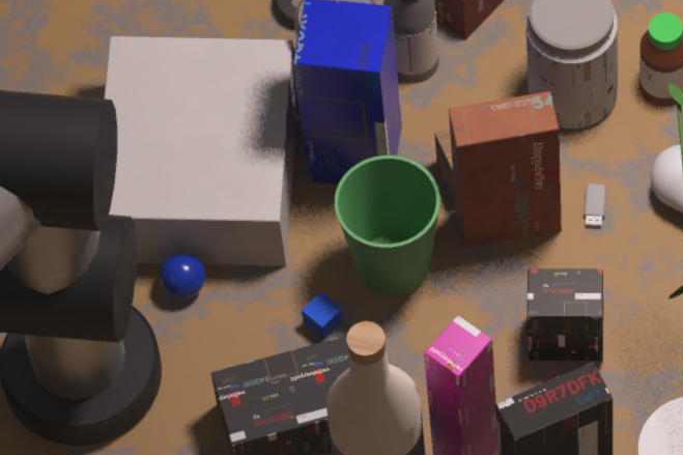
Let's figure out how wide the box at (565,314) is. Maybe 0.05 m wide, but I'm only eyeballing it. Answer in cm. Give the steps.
Depth ≈ 350.6 cm
Edge pixels: (527, 314), (602, 314)
Span in pixels = 602 − 527 = 75 px
Focal length ≈ 4140 px
Actual span = depth × span in pixels ÷ focal length = 350.6 × 75 ÷ 4140 = 6.4 cm
